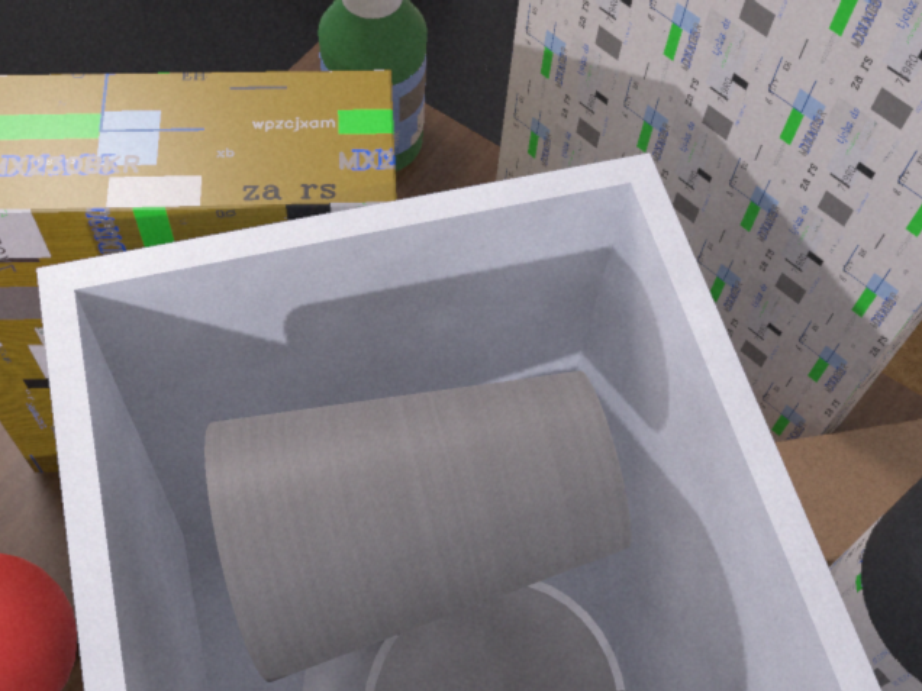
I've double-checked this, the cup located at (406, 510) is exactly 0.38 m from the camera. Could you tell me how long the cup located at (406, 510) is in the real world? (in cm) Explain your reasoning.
Depth ≈ 38.0 cm, as given
Edge pixels: (221, 557), (616, 458)
Span in pixels = √((616 − 221)² + (557 − 458)²) = 407 px
Focal length ≈ 1180 px
Real span = depth × span in pixels / focal length = 38.0 × 407 / 1180 = 13.1 cm
